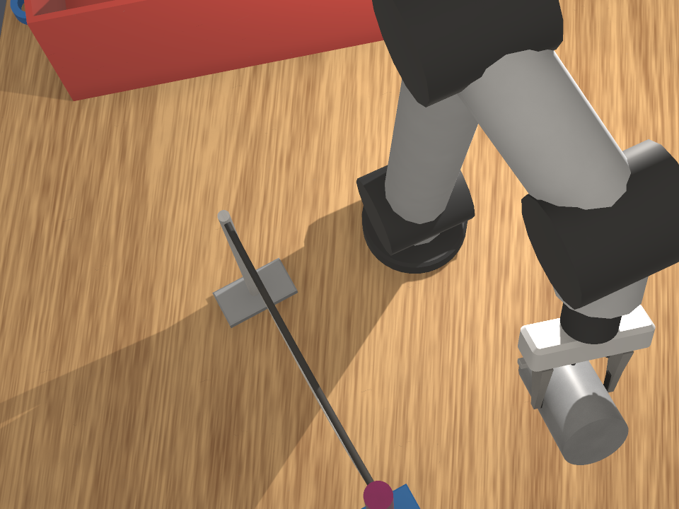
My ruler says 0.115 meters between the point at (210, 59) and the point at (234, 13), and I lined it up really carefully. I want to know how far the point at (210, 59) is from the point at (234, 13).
0.115 meters

